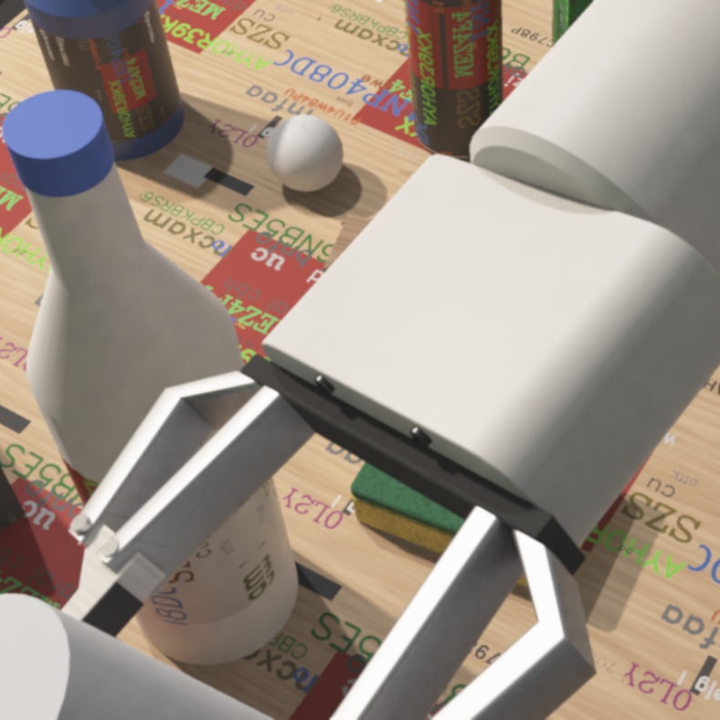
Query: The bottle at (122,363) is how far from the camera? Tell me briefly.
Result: 51.1 cm, roughly.
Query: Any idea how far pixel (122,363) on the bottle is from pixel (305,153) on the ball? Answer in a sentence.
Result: The distance is about 32.8 cm.
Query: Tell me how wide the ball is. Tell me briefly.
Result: Looks like 4.2 cm.
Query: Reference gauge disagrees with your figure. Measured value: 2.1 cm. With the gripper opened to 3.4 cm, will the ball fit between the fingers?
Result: yes
